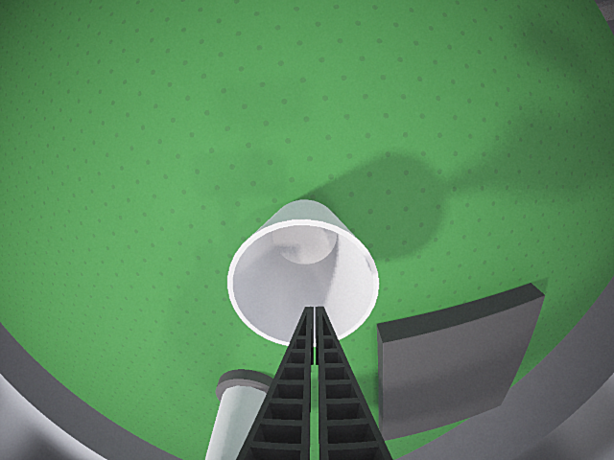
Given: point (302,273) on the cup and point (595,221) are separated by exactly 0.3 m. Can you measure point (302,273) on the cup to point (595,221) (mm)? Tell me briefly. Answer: Straight line: 300 millimeters.
